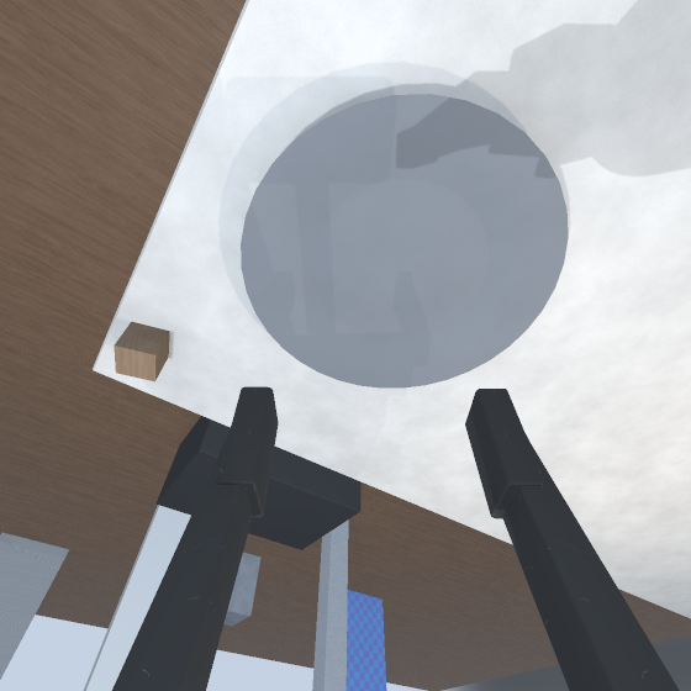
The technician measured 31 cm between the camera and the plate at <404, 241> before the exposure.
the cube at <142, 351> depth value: 35 cm
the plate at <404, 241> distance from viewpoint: 31 cm
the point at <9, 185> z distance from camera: 104 cm
